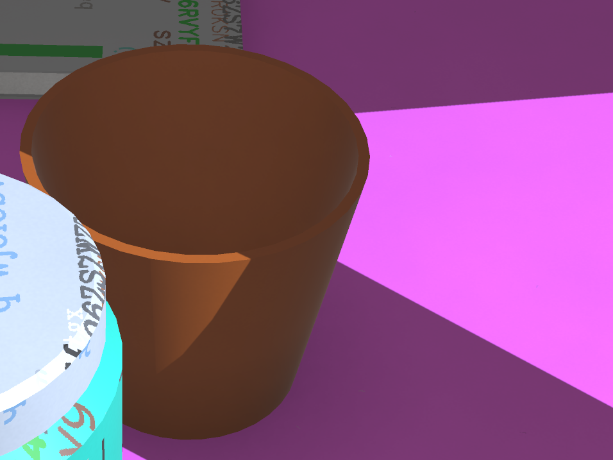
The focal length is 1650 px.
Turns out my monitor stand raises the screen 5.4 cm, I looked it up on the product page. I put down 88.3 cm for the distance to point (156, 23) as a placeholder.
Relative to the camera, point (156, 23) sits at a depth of 59.2 cm.
